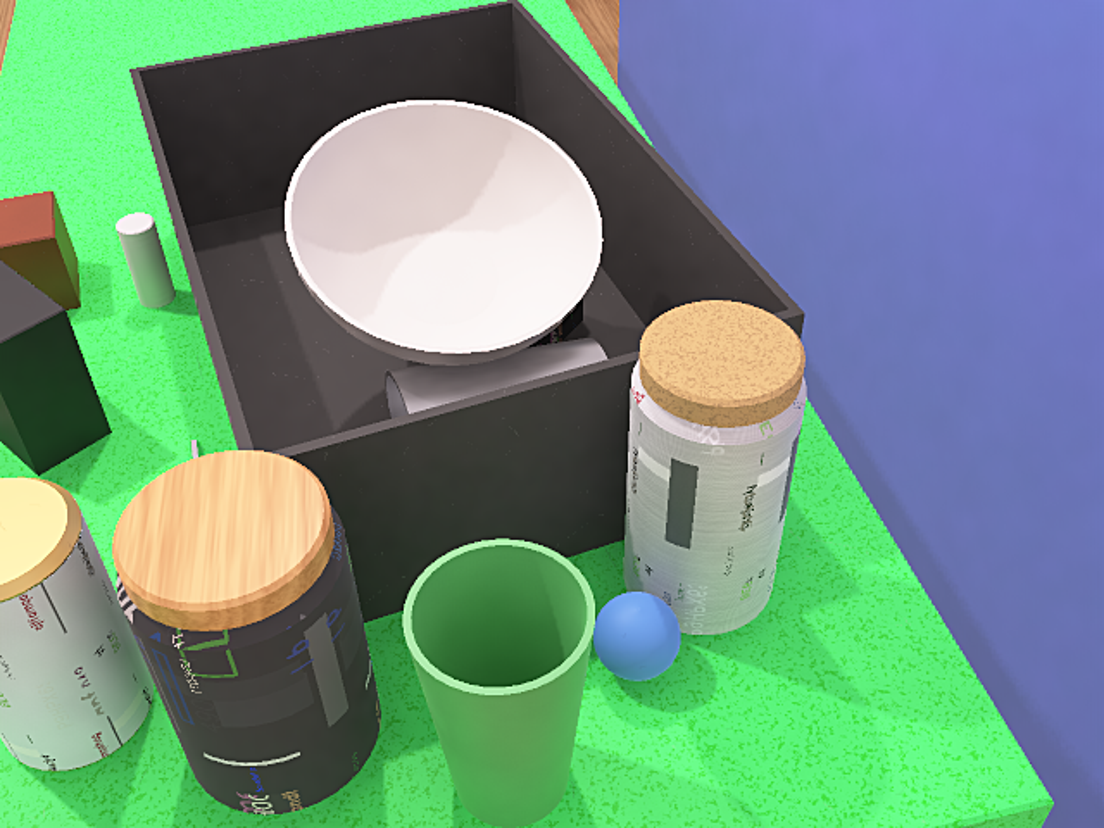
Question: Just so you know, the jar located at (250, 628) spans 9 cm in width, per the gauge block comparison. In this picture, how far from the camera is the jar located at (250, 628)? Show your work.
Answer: Actual size ≈ 9.0 cm (from the question)
Endpoints: (150, 675), (357, 587)
Size in the image = √((357 − 150)² + (675 − 587)²) = 225 px
Focal length ≈ 1160 px
Depth = focal length × actual size / size in the image = 1160 × 9.0 / 225 = 46.4 cm
